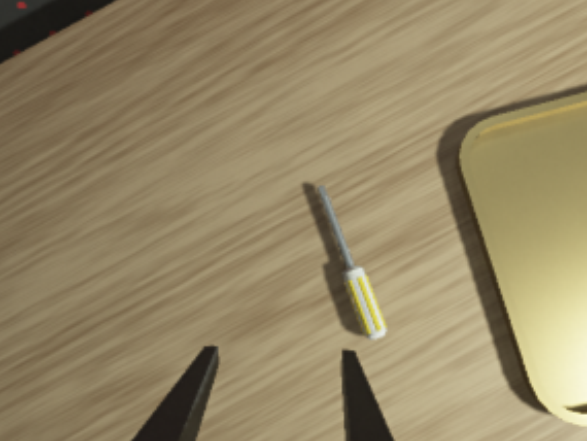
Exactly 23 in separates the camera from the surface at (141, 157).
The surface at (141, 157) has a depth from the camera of 23 in.
